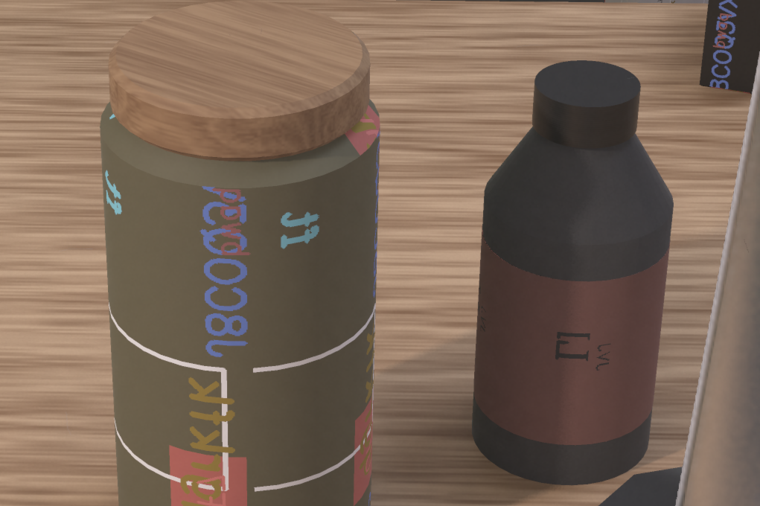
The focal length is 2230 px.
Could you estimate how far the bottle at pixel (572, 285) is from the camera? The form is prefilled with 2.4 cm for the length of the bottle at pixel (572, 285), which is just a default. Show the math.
True size ≈ 12.9 cm
Edge pixels: (560, 485), (587, 61)
Apparent size = √((587 - 560)² + (485 - 61)²) = 425 px
Depth = focal length × true size / apparent size = 2230 × 12.9 / 425 = 67.7 cm
